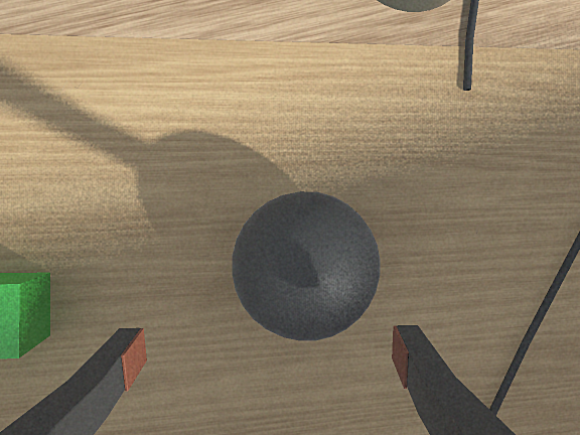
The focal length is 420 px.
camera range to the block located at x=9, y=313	177 millimetres
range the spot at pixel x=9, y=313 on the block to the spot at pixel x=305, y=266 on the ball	126 millimetres
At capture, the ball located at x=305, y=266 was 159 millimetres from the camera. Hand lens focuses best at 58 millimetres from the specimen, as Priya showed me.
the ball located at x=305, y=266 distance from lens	159 millimetres
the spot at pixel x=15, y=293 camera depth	177 millimetres
